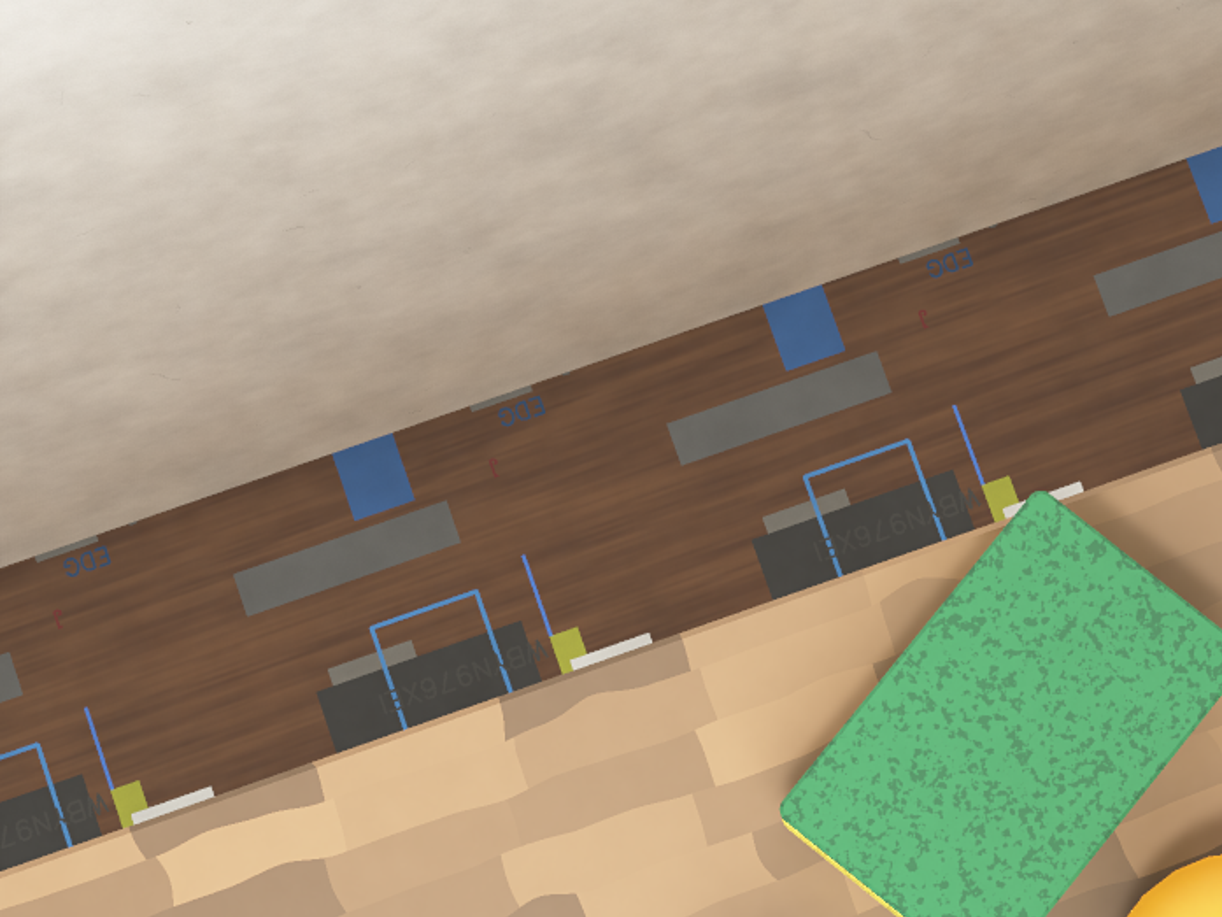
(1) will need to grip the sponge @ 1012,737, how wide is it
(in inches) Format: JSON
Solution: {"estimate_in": 2.7}
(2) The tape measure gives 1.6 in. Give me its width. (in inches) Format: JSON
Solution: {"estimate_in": 1.6}
